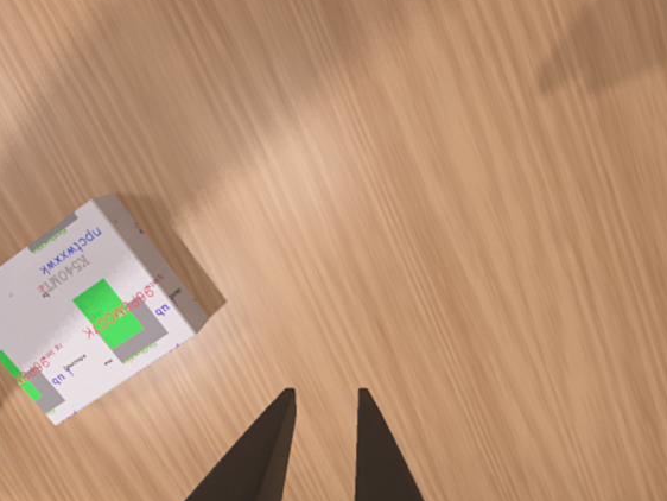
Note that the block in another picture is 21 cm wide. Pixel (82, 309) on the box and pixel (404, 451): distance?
18.8 cm.
